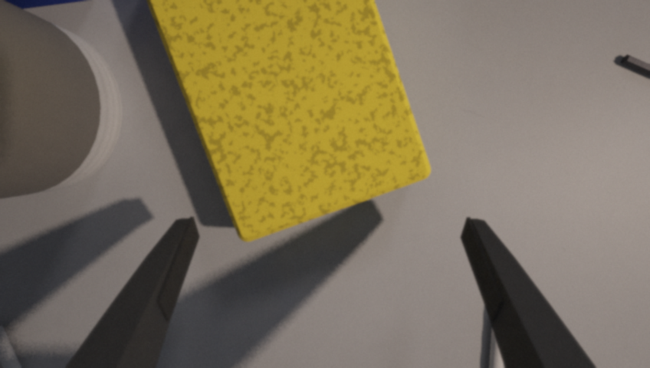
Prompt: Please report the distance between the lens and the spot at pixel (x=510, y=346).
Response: 9.7 cm

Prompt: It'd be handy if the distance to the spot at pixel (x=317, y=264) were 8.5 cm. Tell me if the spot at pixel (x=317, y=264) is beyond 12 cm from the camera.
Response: Yes

